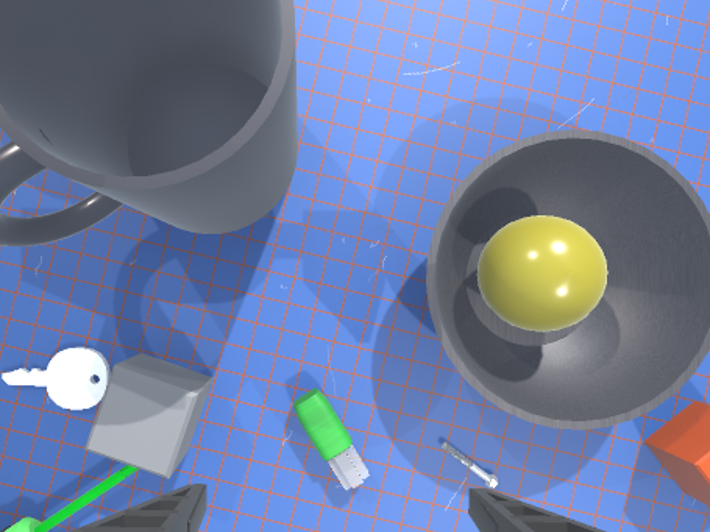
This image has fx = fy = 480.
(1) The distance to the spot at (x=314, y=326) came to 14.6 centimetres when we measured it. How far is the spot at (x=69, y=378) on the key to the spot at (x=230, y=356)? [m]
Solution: 0.049 m.
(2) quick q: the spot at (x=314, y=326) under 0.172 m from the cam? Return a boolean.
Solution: True
